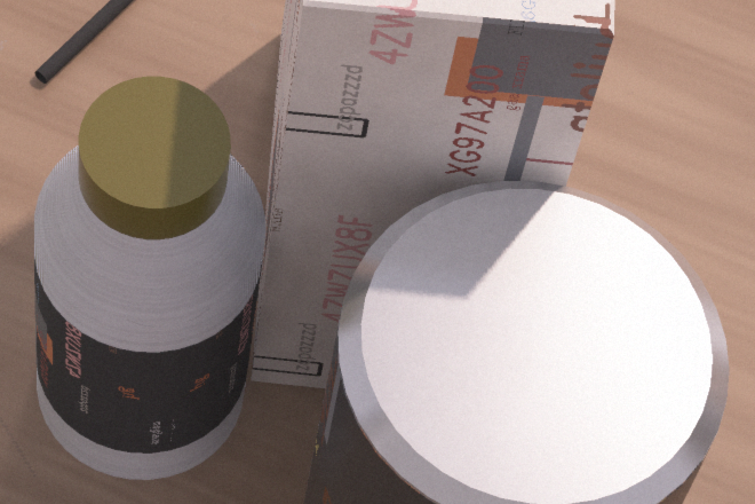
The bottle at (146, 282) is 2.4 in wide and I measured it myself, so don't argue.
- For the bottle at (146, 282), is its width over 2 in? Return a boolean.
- true
